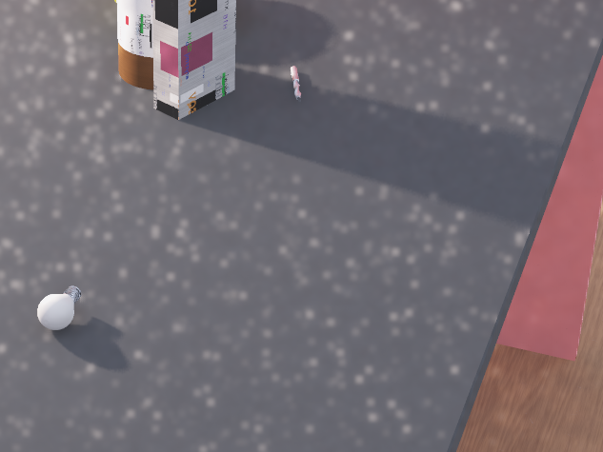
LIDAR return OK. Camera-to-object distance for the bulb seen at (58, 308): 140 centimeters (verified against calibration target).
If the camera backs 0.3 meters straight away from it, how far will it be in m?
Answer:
That comes to 1.7 meters.
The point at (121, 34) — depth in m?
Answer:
The camera is 1.76 meters from the point at (121, 34).
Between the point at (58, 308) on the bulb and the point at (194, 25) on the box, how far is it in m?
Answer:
0.4 meters
